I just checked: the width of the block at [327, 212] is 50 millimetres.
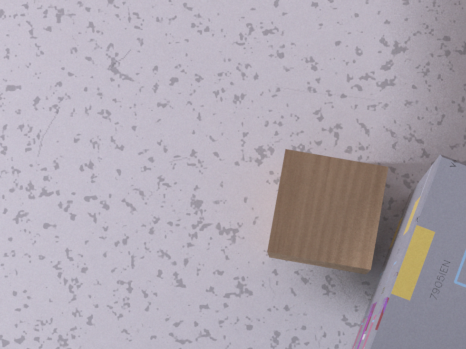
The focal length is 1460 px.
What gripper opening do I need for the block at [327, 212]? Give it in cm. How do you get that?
True size = 5.0 cm (your figure)
Answer: 5.0 cm
